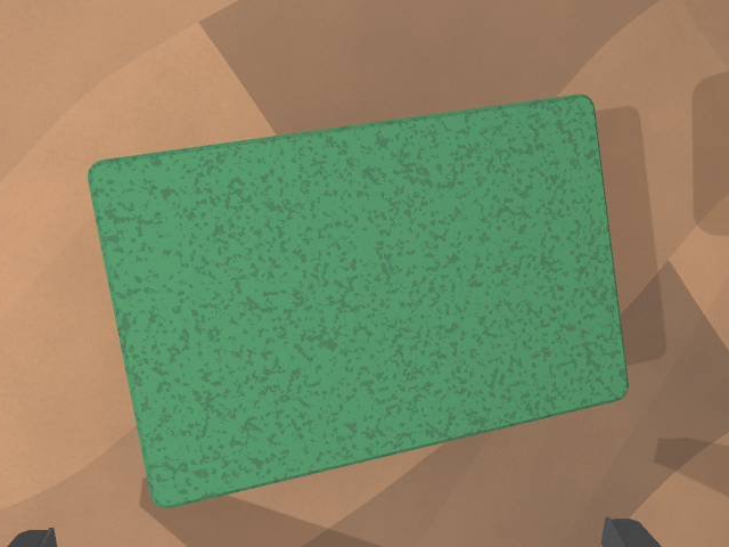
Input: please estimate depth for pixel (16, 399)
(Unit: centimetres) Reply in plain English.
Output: It's roughly 14.5cm from the lens.
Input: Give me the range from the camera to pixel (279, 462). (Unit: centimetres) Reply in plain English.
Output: About 12.2cm from the camera.
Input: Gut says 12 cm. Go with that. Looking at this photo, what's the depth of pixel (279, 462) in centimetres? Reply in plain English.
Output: The depth is 12.2cm.
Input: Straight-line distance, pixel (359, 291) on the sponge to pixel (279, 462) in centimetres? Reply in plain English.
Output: Just about 3.6cm.
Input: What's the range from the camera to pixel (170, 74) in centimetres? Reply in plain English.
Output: I'd say 14.9cm.
